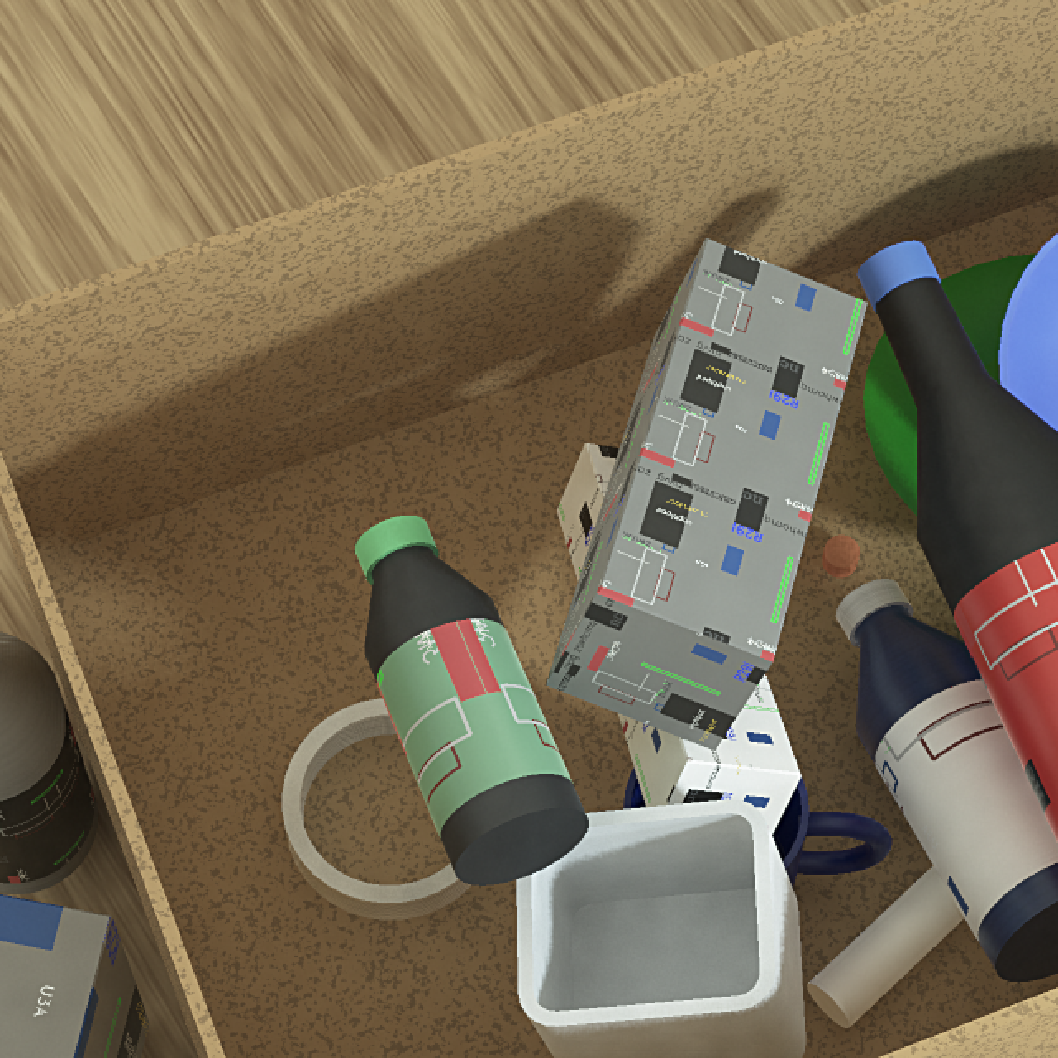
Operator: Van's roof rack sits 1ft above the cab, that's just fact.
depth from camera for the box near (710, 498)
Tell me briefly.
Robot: Roughly 4.4ft from the viewpoint.
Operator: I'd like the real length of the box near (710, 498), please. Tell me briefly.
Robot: Roughly 0.6ft.
